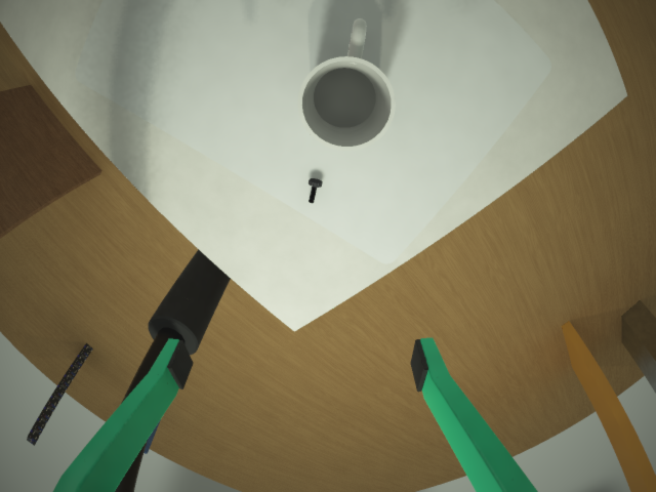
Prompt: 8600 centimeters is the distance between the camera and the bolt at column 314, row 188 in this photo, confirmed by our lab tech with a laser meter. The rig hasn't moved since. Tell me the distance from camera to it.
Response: Roughly 31.8 centimeters. The 8600 centimeters figure must have the wrong number or unit.

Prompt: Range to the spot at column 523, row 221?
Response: 134 centimeters

